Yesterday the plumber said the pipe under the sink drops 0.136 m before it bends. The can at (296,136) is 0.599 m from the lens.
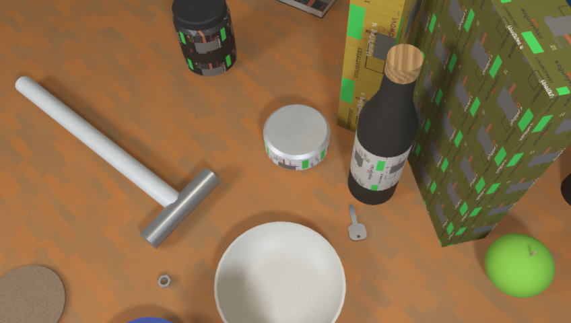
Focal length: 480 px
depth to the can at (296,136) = 0.599 m
